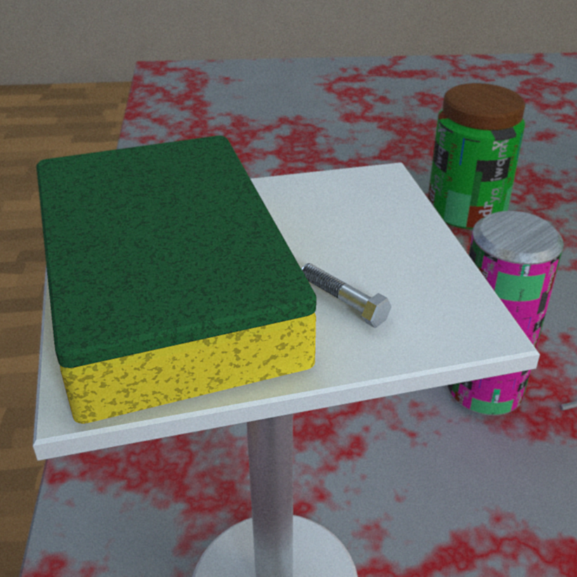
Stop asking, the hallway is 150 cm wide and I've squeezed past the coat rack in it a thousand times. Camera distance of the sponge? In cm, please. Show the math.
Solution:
Real size ≈ 6.9 cm
Edge pixels: (49, 295), (283, 238)
Apparent size = √((283 − 49)² + (295 − 238)²) = 241 px
Focal length ≈ 730 px
Distance from the camera = focal length × real size ÷ apparent size = 730 × 6.9 ÷ 241 = 20.9 cm
